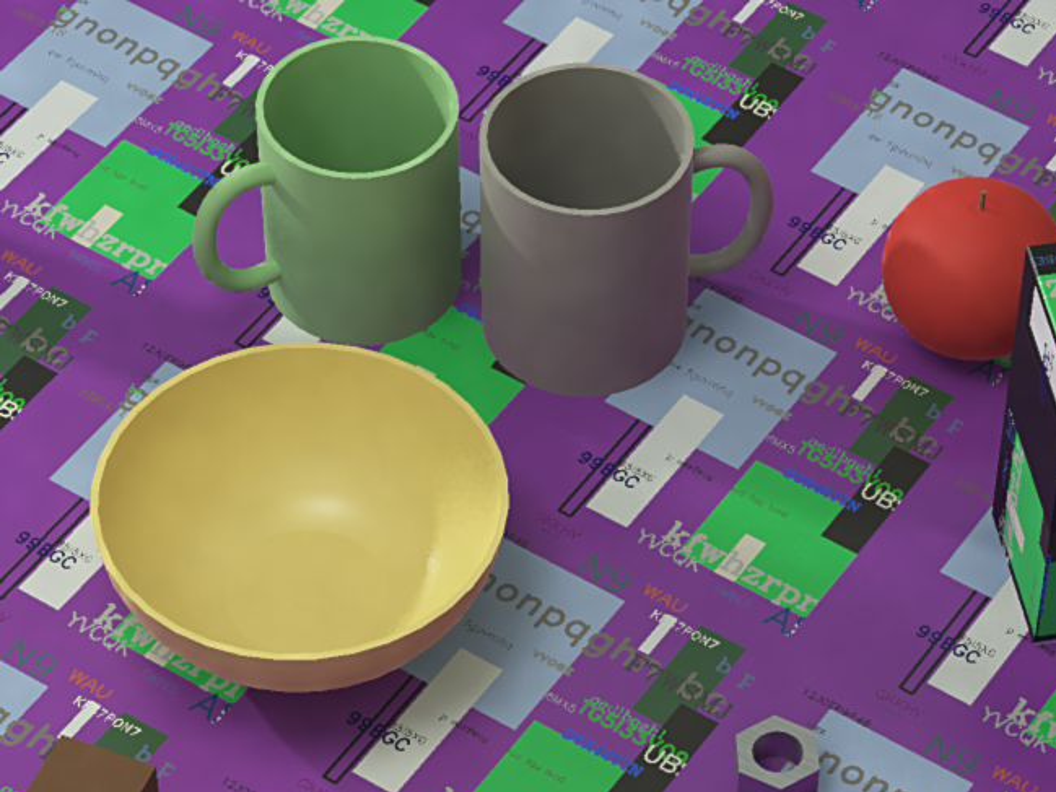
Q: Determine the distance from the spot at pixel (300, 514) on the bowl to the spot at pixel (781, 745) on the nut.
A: 0.23 meters.
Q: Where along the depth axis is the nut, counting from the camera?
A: 1.75 meters.
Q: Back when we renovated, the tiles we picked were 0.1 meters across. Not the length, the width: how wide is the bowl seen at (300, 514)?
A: 0.16 meters.
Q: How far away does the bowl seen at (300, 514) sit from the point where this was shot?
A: 1.81 meters.
